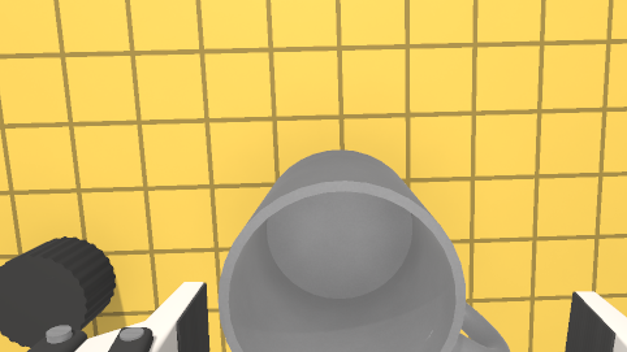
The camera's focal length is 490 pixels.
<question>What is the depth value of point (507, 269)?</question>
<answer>Estimated at 22.5cm.</answer>
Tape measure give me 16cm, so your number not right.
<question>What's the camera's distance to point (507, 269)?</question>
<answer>The depth is 16cm.</answer>
